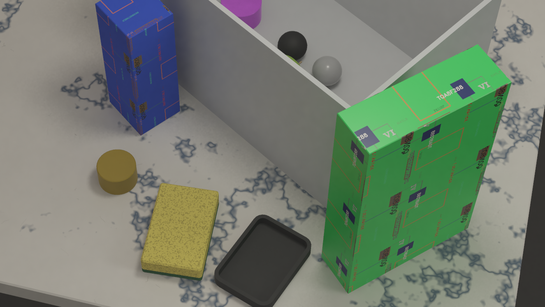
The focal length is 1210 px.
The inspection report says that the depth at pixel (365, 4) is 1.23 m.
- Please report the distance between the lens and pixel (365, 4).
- 1.23 m
